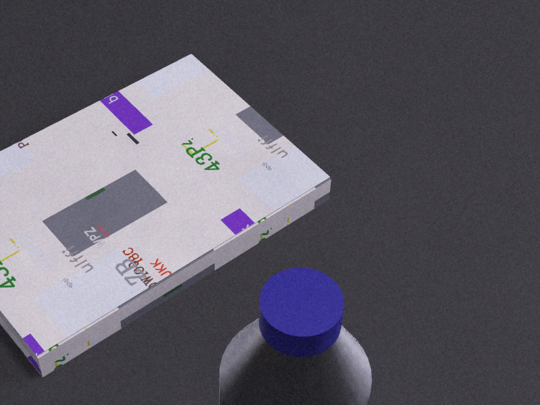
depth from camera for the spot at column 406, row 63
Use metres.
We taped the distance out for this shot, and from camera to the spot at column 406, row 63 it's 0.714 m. 0.714 m.
